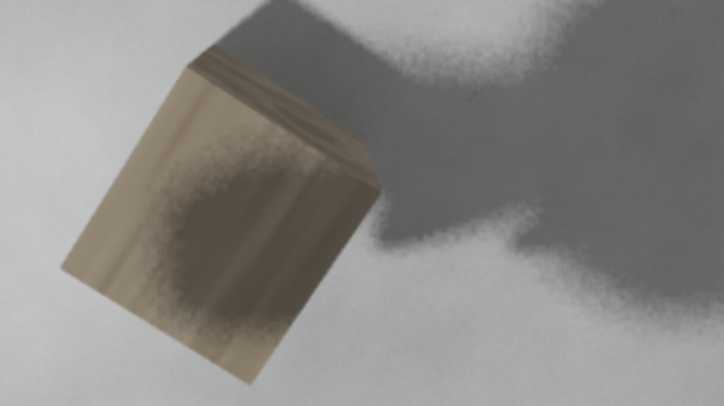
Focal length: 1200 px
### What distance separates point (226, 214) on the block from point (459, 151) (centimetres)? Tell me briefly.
A string stretched from point (226, 214) on the block to point (459, 151) would measure 7.5 centimeters.

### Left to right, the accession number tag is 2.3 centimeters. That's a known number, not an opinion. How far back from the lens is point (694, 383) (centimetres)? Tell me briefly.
The distance from the camera to point (694, 383) is 26.9 centimeters.

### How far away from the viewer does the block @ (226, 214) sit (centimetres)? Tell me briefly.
In camera coordinates, the block @ (226, 214) has a depth of 19.7 centimeters.

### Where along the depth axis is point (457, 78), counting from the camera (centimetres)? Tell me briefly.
The distance between the lens and point (457, 78) is 25.4 centimeters.

